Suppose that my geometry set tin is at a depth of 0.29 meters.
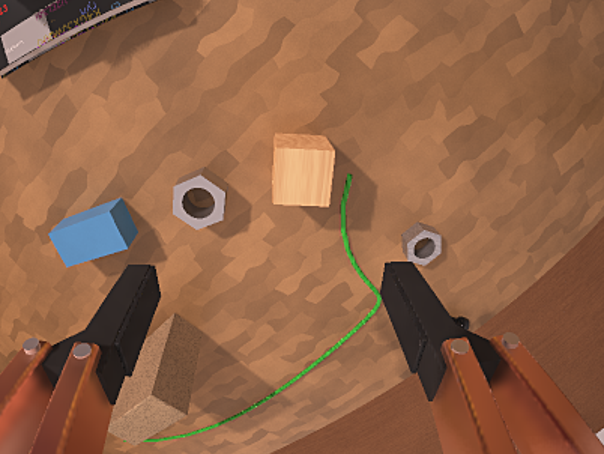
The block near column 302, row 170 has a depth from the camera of 0.198 meters.
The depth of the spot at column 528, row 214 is 0.266 meters.
